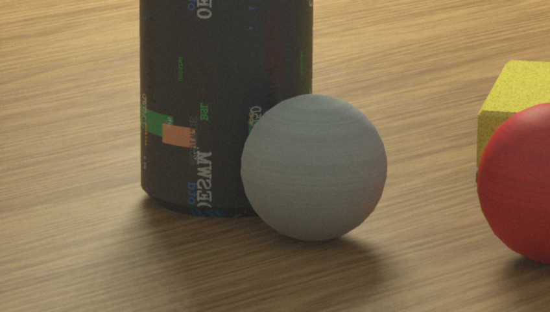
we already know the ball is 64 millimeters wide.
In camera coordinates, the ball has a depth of 975 millimeters.
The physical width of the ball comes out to 64 millimeters.
